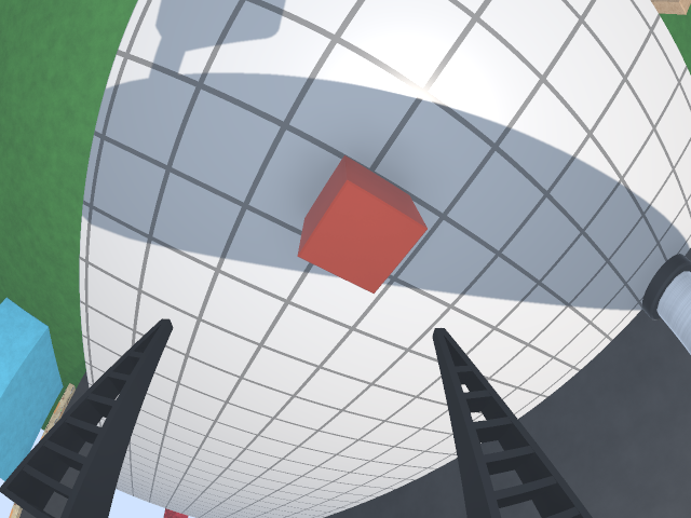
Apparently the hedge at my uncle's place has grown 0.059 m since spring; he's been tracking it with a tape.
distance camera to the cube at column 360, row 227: 0.161 m
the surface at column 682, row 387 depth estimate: 0.251 m
